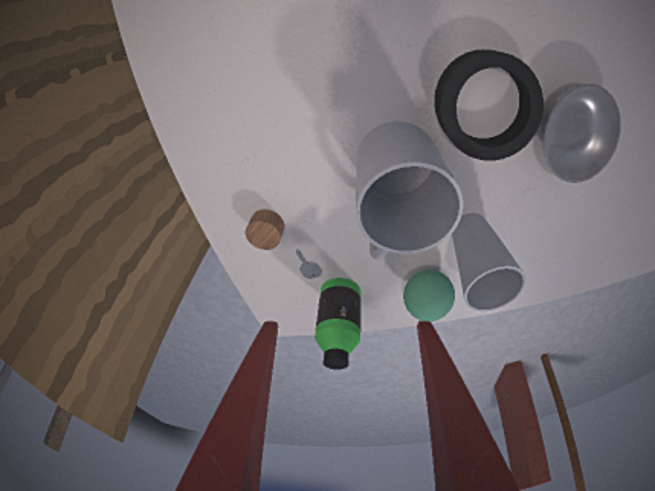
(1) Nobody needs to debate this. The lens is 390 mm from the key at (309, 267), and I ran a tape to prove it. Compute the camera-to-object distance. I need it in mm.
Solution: 390 mm
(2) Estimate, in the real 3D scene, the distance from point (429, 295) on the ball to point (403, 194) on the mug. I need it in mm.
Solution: ~122 mm
